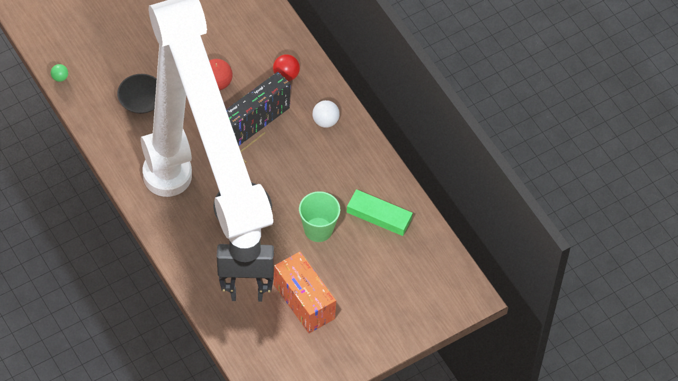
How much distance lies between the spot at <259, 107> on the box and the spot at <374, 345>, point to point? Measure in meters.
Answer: 0.56 m.
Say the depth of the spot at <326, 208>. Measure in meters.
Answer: 4.7 m.
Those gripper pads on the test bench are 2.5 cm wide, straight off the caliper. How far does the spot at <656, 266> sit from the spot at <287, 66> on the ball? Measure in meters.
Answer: 1.27 m.
